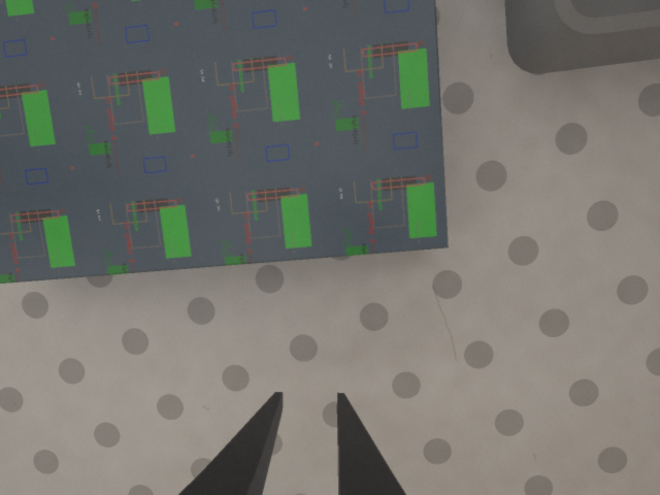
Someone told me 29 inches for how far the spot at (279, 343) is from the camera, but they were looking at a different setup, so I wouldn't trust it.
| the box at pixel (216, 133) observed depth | 5 inches |
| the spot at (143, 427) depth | 7 inches |
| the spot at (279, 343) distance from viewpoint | 7 inches |
